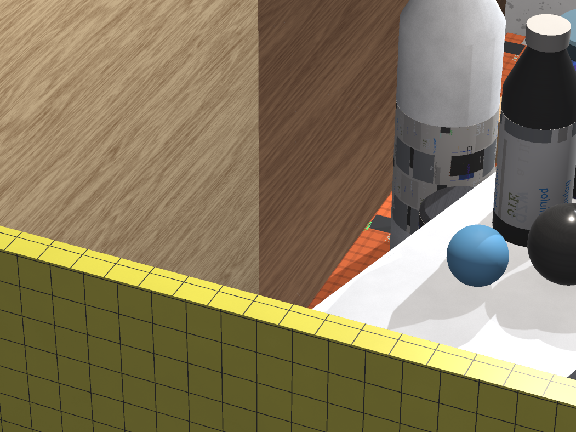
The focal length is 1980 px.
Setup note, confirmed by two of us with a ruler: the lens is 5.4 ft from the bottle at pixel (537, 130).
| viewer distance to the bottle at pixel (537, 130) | 5.4 ft |
